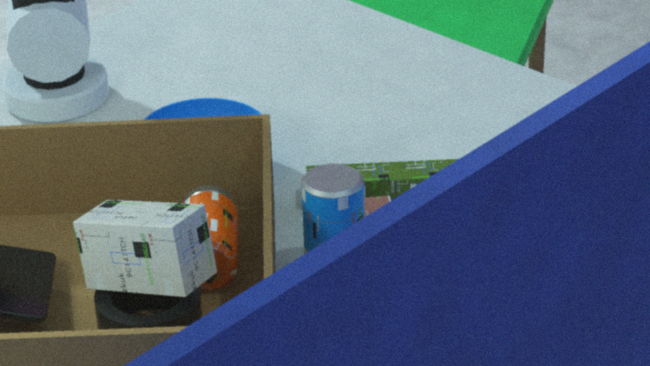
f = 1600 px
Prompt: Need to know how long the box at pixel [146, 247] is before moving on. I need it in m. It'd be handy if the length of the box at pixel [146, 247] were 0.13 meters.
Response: 0.14

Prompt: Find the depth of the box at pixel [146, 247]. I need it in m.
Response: 1.59

